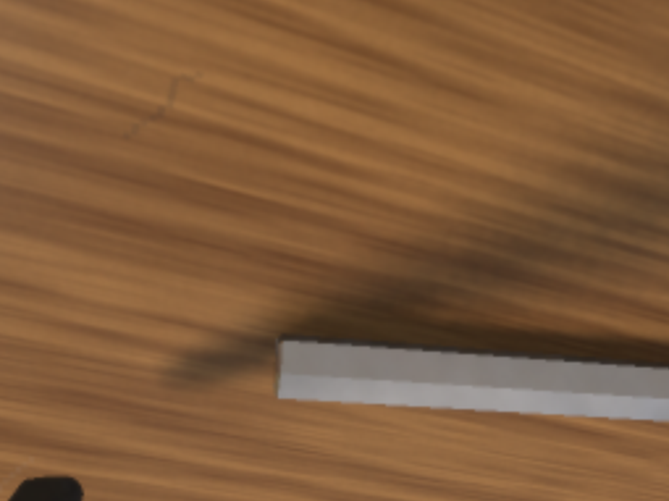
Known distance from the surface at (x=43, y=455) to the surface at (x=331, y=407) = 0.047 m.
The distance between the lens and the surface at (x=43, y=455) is 0.145 m.
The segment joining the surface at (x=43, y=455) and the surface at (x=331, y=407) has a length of 0.047 m.
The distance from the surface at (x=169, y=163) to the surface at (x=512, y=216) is 0.046 m.
